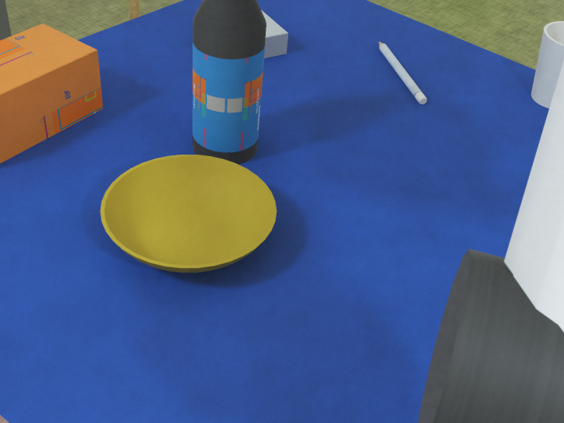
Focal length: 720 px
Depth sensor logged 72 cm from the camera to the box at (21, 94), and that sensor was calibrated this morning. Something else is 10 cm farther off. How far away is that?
82 cm
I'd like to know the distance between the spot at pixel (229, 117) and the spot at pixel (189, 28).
32.4 cm
